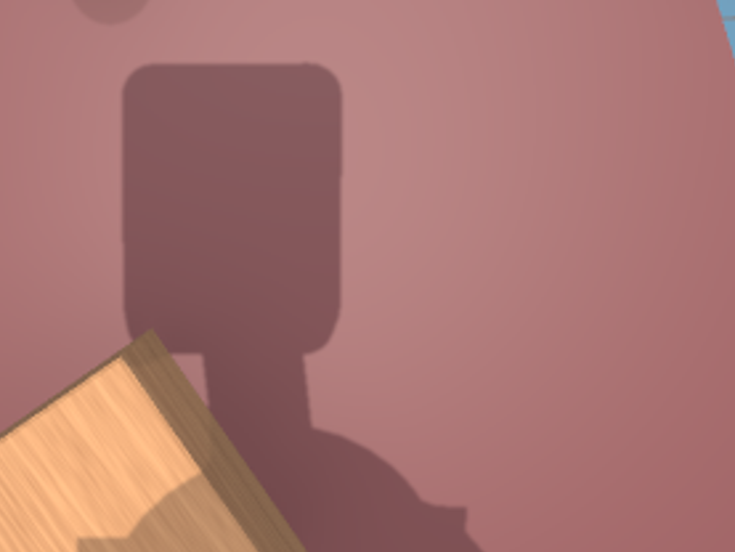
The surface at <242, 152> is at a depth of 0.32 m.
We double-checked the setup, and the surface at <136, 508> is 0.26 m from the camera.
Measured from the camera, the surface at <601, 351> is 0.331 m away.
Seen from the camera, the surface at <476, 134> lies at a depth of 0.326 m.
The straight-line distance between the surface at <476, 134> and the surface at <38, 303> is 0.118 m.
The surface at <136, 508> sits 0.26 m from the camera.
